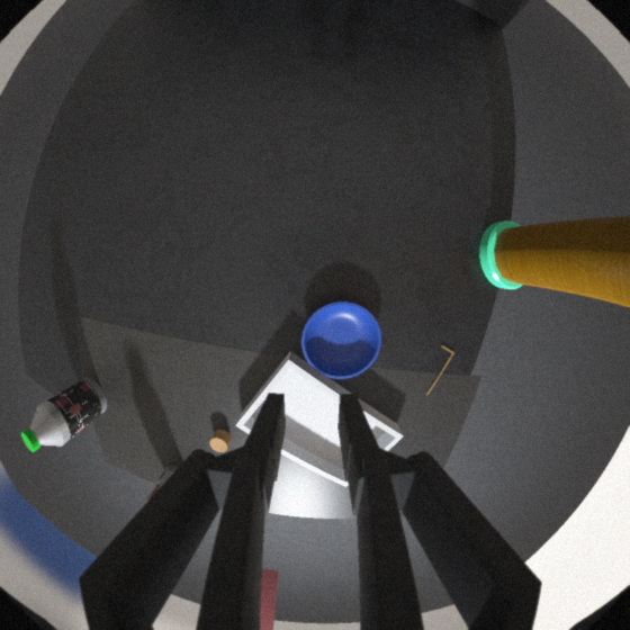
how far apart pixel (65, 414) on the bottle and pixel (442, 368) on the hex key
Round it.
21 inches.

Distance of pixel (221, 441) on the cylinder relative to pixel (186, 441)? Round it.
3 inches.

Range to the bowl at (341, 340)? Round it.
11 inches.

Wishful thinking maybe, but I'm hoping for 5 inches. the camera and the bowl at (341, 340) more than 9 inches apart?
Yep.

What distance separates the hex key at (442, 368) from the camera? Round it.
12 inches.

